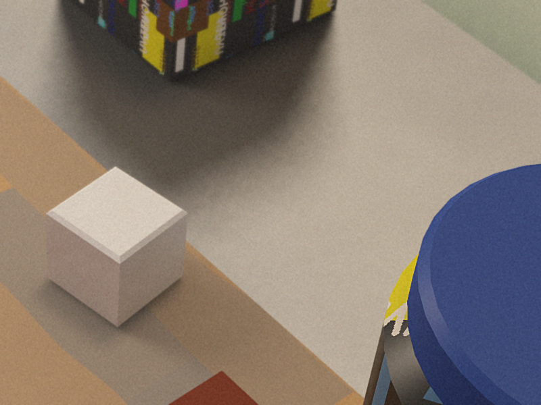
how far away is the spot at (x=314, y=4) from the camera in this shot 0.539 m
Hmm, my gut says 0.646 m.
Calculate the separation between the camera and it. 0.539 m
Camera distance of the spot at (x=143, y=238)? 0.389 m
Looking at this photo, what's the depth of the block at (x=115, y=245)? 0.386 m
